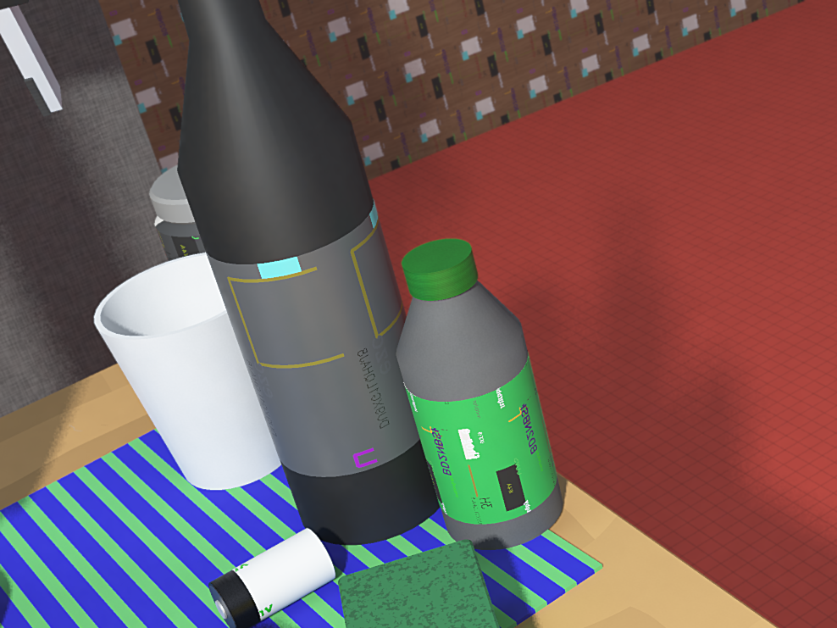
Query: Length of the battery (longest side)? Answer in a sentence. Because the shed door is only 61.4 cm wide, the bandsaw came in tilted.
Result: Along its longest axis, the battery measures 5.3 cm.
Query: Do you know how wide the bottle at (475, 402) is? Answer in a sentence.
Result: The bottle at (475, 402) has a width of 5.4 cm.
